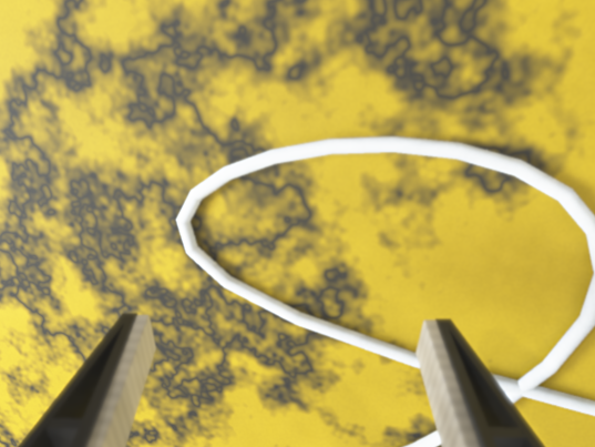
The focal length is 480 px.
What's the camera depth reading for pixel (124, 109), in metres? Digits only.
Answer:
0.125
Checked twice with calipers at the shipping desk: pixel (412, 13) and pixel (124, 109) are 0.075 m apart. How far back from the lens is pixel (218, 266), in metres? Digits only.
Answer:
0.133
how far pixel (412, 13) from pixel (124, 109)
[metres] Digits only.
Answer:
0.075
